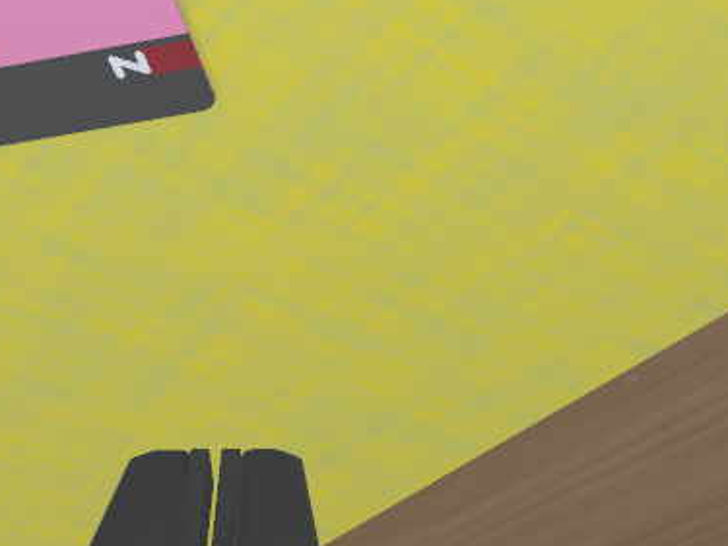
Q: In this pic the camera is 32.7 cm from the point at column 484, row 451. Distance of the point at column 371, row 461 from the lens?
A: 32.8 cm from the camera.
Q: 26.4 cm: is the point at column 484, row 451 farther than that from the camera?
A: Yes.
